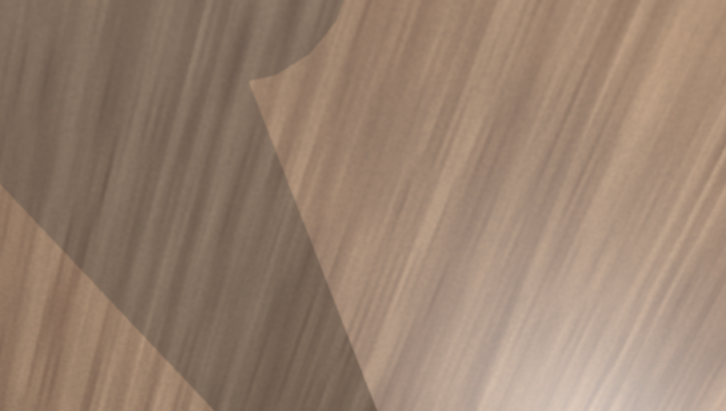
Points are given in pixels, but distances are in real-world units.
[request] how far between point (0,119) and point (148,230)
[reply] Approximately 1 inch.
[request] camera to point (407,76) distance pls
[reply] I'd say 4.1 inches.
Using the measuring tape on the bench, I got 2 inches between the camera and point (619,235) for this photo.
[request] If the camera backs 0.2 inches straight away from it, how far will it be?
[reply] It works out to 2.2 inches.
